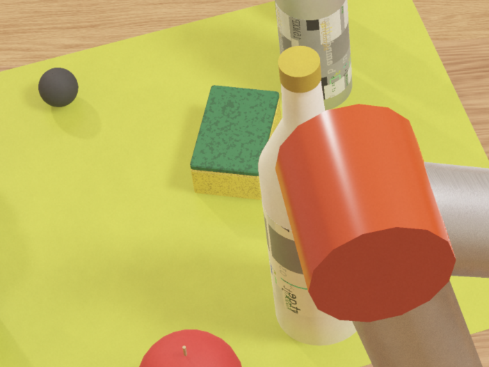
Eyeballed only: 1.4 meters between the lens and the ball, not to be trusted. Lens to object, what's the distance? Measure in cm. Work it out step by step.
Physical size ≈ 3.4 cm
Edge pixels: (38, 87), (78, 87)
Apparent size = 78 − 38 = 40 px
Focal length ≈ 2120 px
Depth = focal length × physical size / apparent size = 2120 × 3.4 / 40 = 180.2 cm
